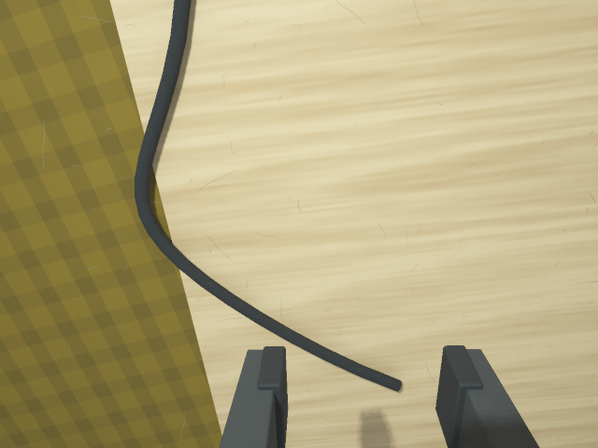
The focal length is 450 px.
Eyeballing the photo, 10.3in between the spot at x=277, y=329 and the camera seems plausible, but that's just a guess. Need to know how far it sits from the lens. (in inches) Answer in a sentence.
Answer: The spot at x=277, y=329 is at a depth of 9.9in.
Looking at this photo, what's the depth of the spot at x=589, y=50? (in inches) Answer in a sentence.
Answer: Measured from the camera, the spot at x=589, y=50 is 7.9in away.
